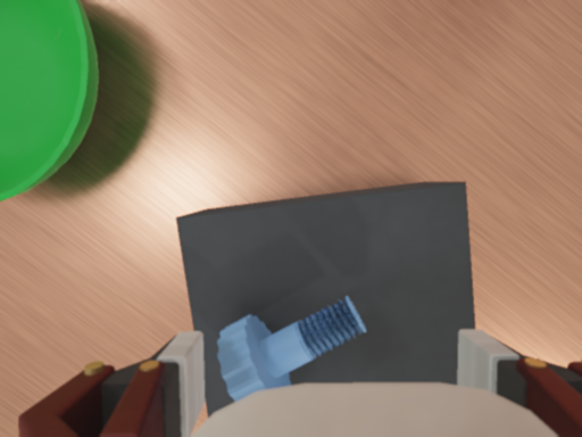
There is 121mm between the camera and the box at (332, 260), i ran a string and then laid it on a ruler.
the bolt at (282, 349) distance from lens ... 103mm
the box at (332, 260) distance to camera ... 121mm
